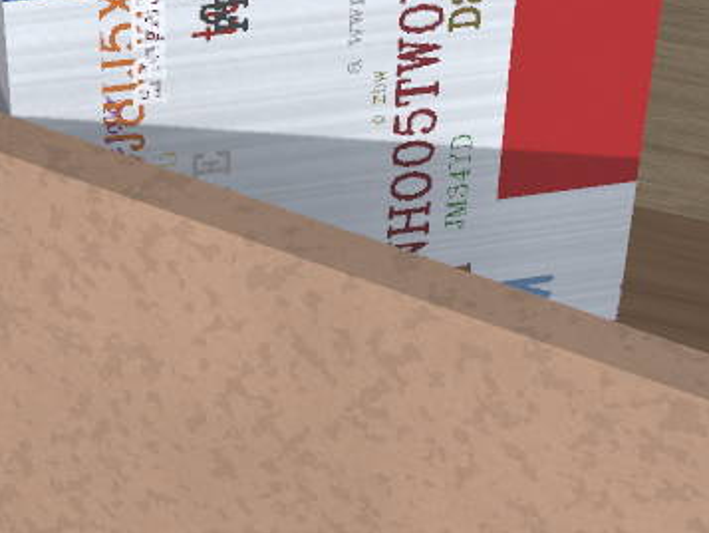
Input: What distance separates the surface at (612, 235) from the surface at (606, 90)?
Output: 21 mm
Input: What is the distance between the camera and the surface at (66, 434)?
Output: 241 mm
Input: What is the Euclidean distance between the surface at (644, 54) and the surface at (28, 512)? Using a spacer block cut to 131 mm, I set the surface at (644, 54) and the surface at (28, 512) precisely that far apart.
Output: 131 mm
